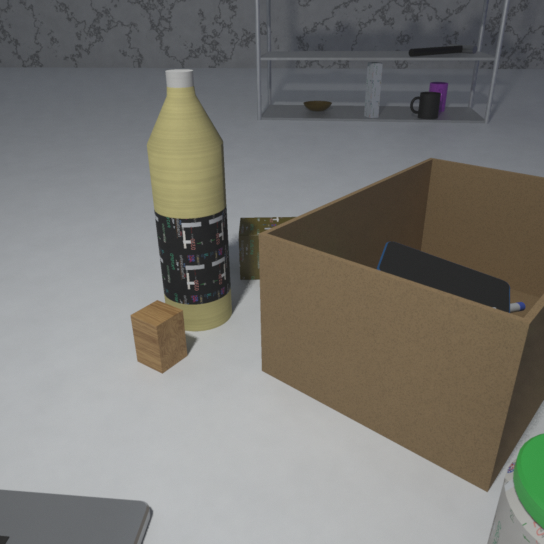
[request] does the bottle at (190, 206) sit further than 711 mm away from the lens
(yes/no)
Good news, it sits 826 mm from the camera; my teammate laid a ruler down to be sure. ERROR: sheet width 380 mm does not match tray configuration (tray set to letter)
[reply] yes
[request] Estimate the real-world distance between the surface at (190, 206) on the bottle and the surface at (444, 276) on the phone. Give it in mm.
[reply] It comes to 412 mm.
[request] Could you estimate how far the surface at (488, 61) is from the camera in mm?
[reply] 4602 mm from the camera.
